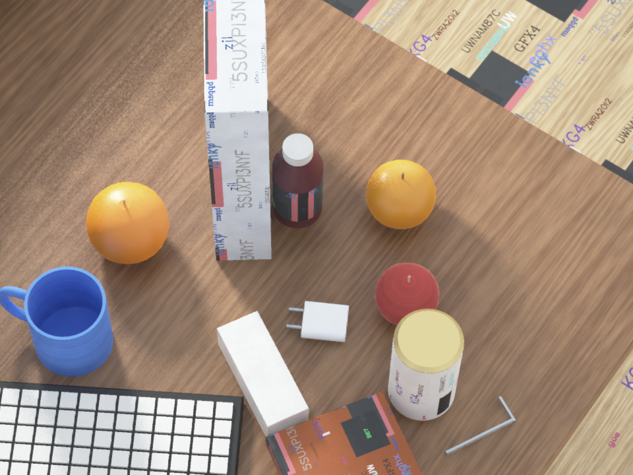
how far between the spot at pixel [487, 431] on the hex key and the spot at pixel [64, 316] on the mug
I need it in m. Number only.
0.4

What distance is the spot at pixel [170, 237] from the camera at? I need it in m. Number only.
2

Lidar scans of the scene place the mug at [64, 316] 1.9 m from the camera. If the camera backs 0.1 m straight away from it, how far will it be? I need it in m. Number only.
2

